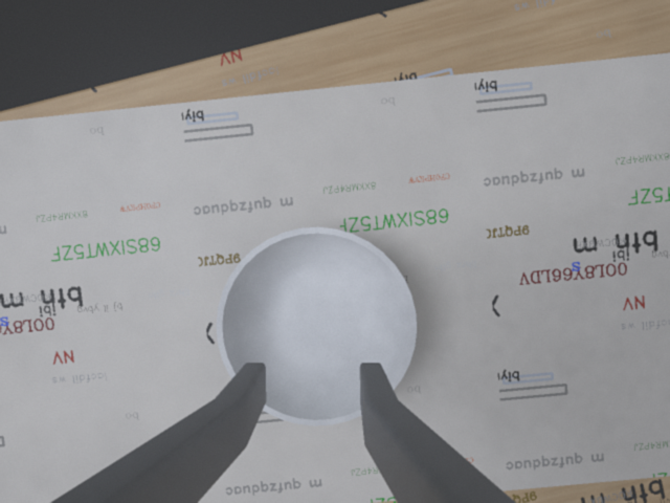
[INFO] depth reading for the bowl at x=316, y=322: 23 cm
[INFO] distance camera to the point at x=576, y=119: 23 cm
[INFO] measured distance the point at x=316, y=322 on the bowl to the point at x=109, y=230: 13 cm
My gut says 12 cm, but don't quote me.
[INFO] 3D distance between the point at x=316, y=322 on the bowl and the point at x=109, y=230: 13 cm
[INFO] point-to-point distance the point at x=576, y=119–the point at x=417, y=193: 10 cm
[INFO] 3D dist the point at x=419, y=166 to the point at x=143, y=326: 18 cm
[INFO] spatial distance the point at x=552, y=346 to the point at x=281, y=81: 21 cm
